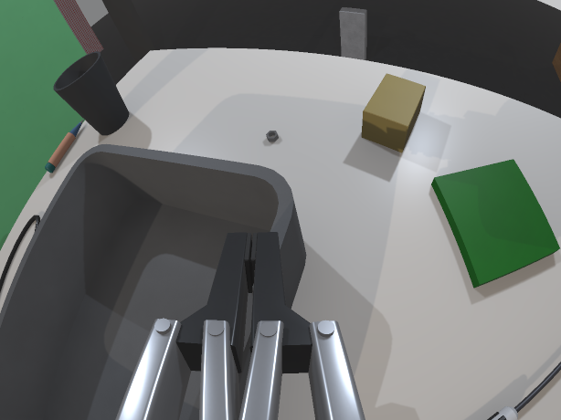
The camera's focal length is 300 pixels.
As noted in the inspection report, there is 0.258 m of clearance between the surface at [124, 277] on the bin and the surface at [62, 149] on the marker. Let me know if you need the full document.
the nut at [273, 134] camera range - 0.299 m
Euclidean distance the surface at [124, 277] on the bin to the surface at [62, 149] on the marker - 0.258 m
